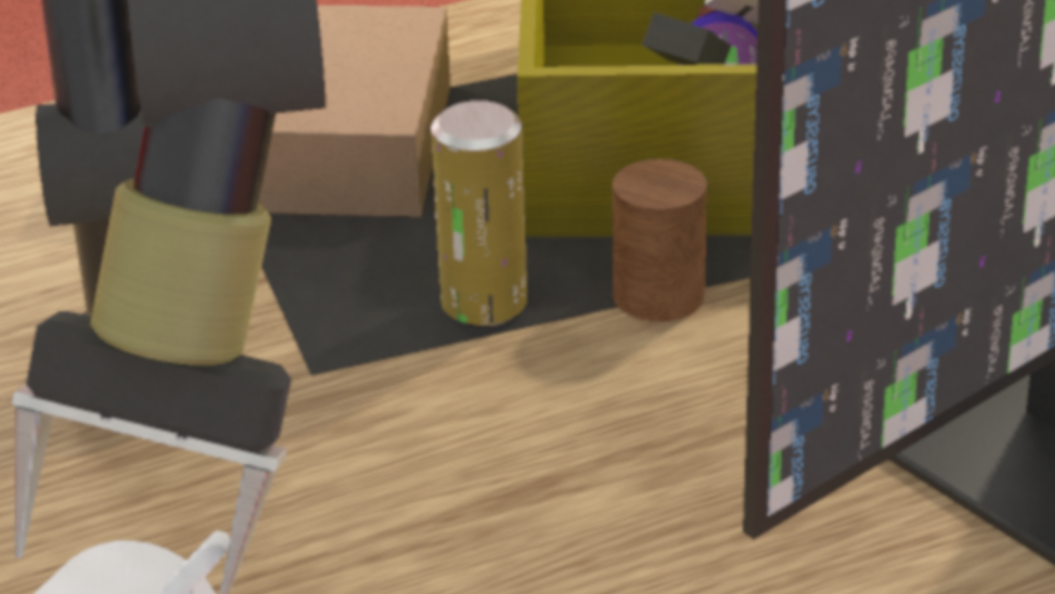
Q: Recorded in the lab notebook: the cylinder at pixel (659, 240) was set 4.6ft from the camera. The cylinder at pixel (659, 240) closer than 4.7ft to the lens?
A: yes
